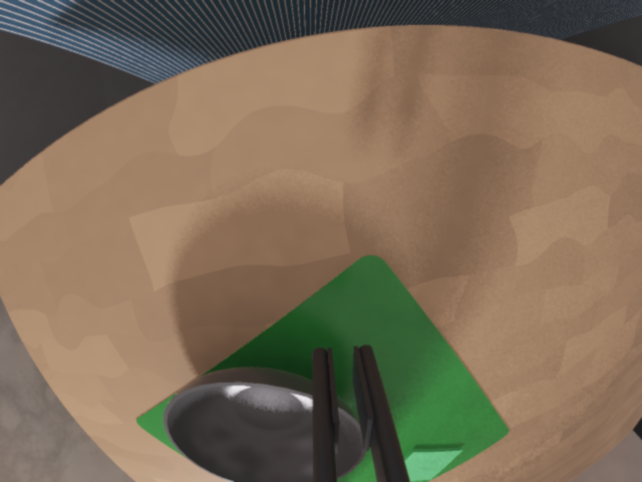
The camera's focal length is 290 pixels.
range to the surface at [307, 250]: 16.5 cm
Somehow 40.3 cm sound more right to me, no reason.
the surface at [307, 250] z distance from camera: 16.5 cm
